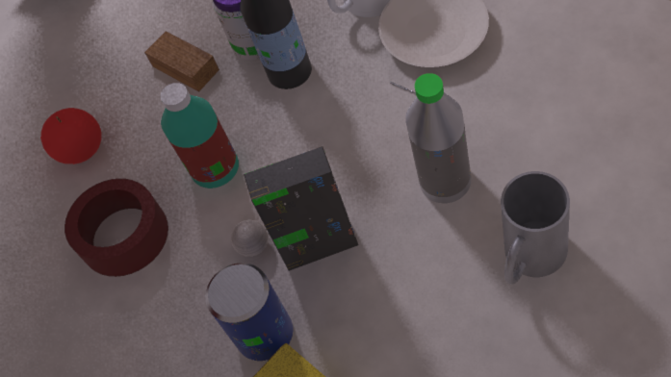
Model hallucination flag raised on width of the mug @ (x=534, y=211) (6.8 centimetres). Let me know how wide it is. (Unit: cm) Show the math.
Depth ≈ 103.7 cm
Endpoints: (503, 228), (568, 225)
Size in the image = √((568 - 503)² + (228 - 225)²) = 65 px
Focal length ≈ 970 px
Real size = depth · size in the image / focal length = 103.7 · 65 / 970 = 6.9 cm
